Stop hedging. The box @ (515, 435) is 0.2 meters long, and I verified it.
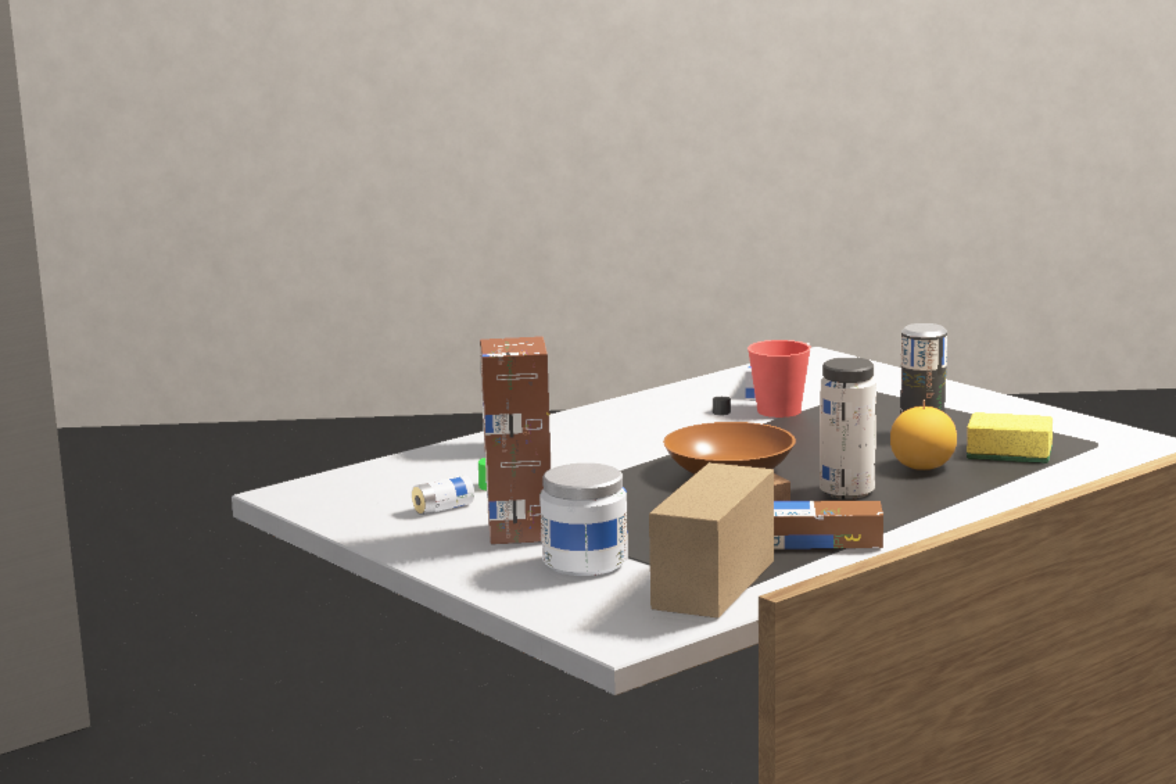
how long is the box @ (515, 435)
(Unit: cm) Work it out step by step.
Actual size = 20.0 cm (from the question)
So the length is 20.0 cm.
